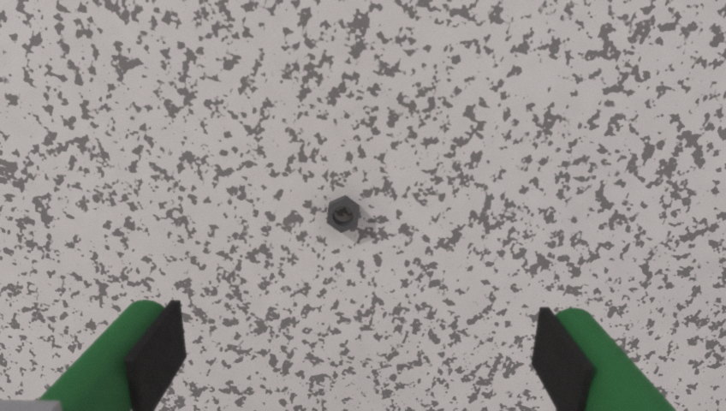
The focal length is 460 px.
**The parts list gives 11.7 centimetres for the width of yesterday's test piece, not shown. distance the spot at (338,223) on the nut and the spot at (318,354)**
6.6 centimetres

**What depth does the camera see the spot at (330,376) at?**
21.4 centimetres

